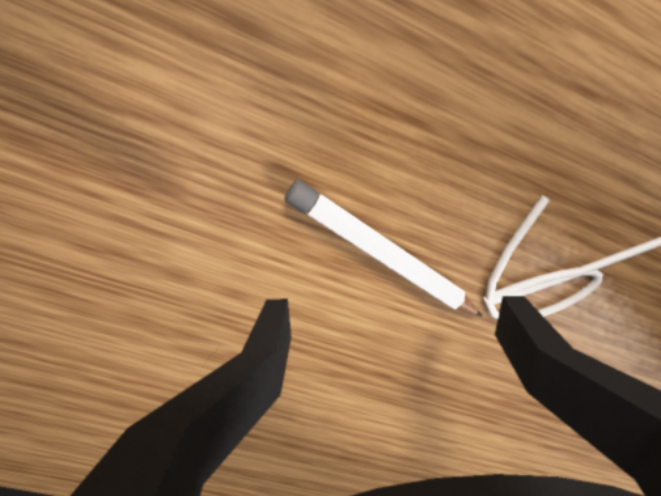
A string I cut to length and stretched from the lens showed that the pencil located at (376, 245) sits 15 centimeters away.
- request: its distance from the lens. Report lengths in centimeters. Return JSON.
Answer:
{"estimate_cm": 15}
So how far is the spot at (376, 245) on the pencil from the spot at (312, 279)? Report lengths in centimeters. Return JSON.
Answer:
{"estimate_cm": 3.8}
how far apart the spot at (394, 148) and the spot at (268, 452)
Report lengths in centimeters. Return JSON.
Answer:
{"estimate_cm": 21}
